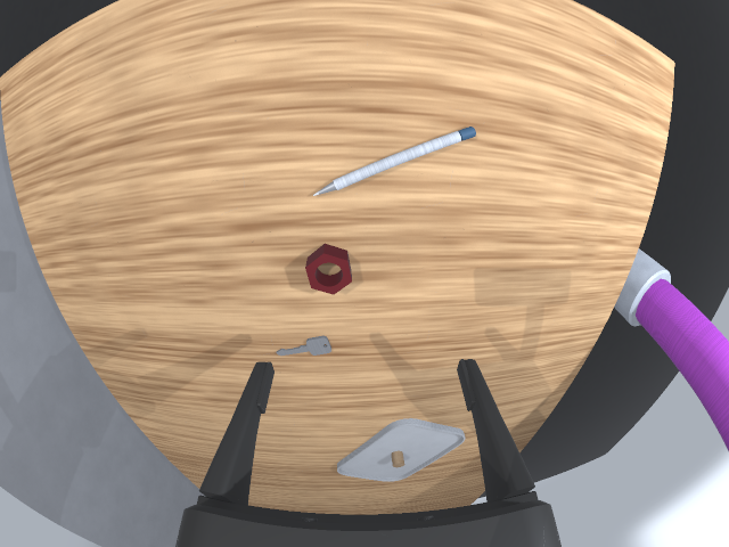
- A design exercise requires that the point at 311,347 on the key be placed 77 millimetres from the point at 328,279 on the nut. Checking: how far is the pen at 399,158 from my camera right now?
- about 196 millimetres
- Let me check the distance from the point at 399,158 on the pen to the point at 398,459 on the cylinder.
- about 410 millimetres
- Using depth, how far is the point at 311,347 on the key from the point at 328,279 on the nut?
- about 81 millimetres
